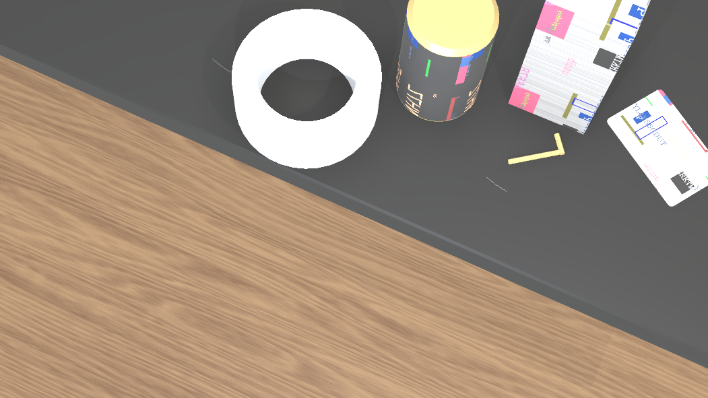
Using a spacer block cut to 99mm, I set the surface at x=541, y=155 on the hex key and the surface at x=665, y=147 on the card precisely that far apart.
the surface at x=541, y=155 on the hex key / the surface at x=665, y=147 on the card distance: 99mm
